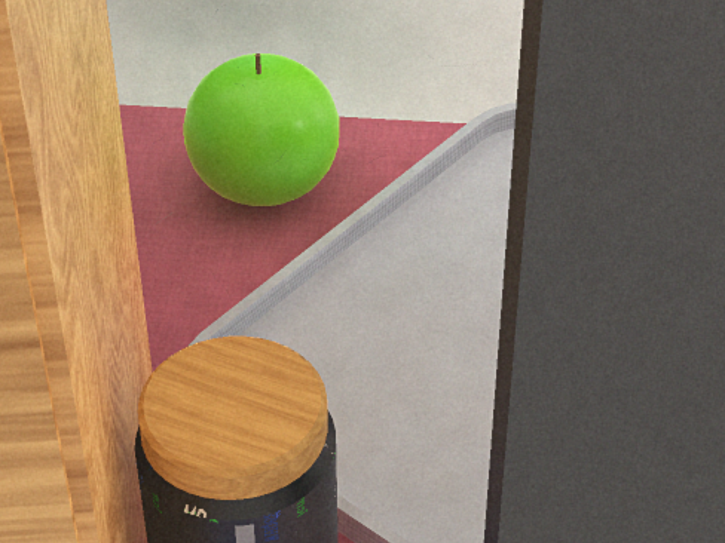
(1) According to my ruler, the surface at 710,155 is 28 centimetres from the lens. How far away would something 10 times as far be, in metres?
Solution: 2.8 m
